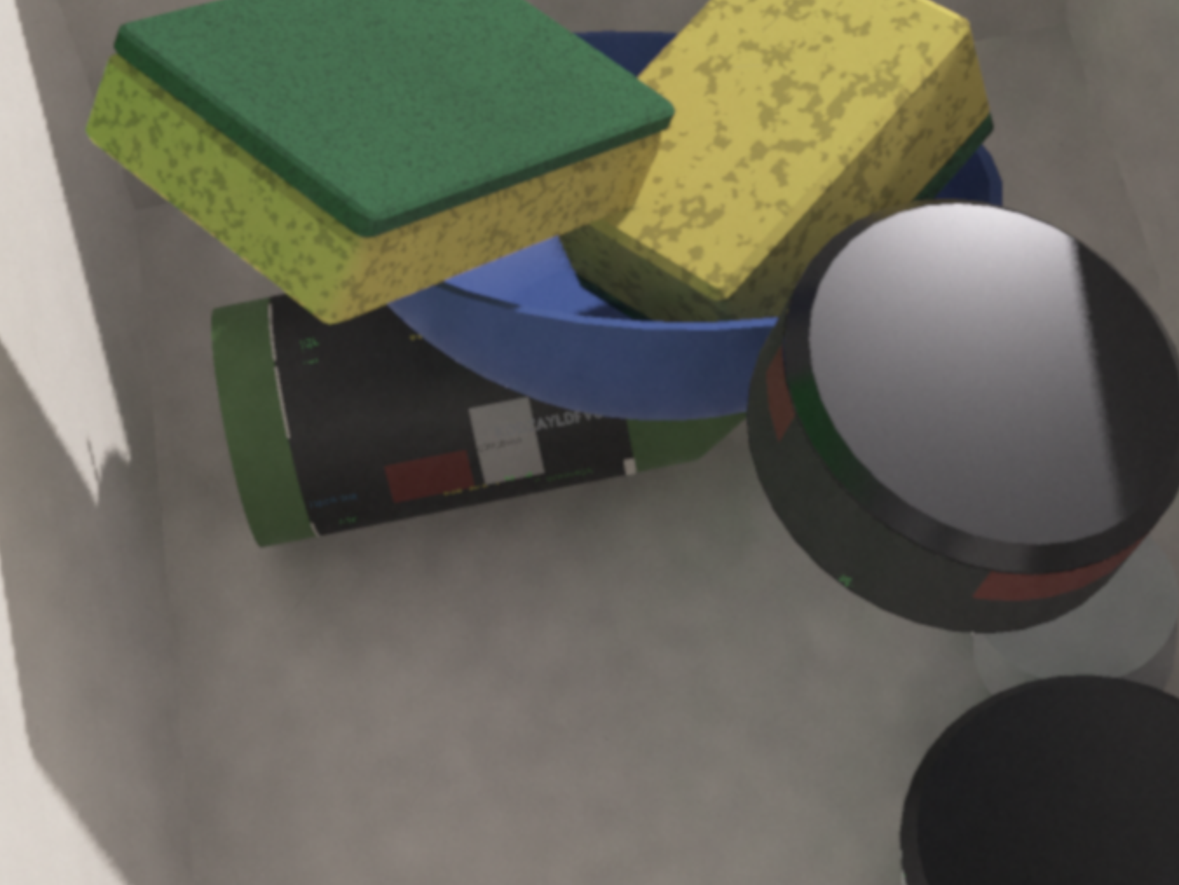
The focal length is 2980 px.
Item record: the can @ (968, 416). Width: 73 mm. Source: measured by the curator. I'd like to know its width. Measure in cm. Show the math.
Real span ≈ 7.3 cm (from the question)
Answer: 7.3 cm
